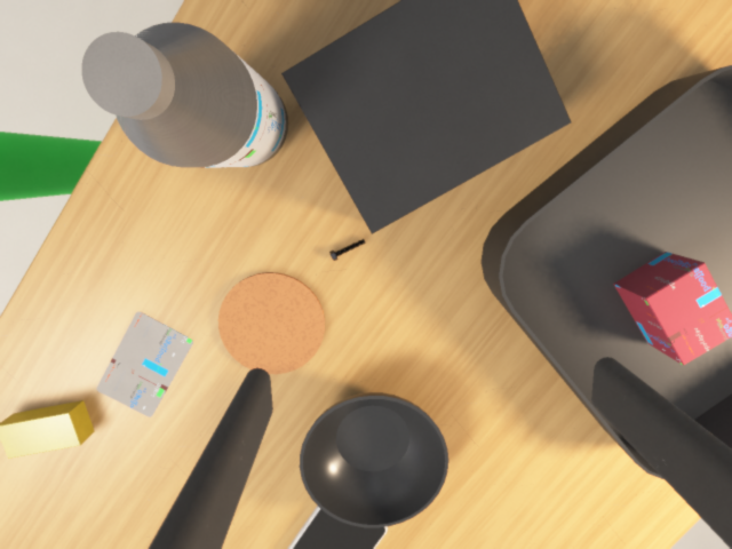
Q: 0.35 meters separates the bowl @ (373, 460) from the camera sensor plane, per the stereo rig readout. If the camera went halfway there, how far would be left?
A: Going by the figure you gave, it's 0.175 meters.
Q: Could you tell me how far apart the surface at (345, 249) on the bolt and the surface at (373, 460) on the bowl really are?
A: It comes to 0.159 meters.
